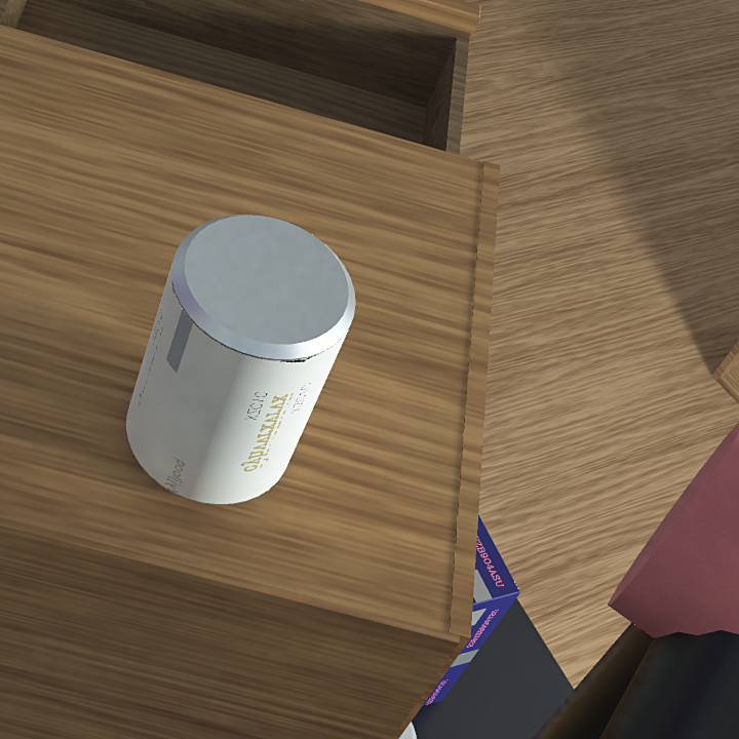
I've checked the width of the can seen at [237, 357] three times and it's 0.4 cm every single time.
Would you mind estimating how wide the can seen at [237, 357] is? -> 0.4 cm can't be right. It looks like about 7.1 cm.
